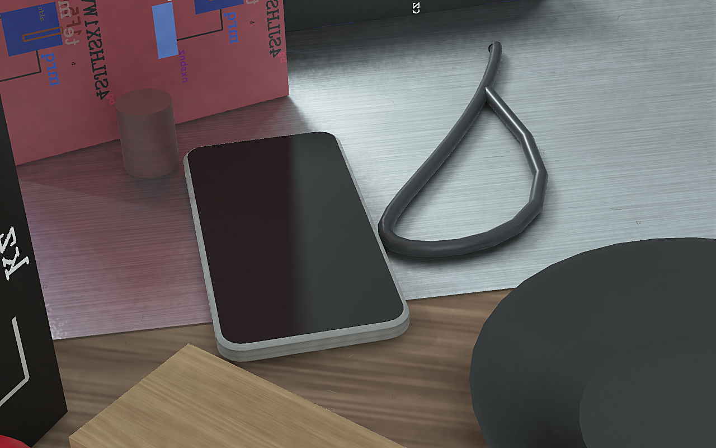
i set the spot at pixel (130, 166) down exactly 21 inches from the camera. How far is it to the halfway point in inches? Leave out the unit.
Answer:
10.5
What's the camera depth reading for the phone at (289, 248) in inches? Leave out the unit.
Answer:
18.6
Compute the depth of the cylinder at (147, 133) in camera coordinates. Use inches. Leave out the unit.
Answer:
20.5
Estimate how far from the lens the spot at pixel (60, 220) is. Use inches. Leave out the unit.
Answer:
20
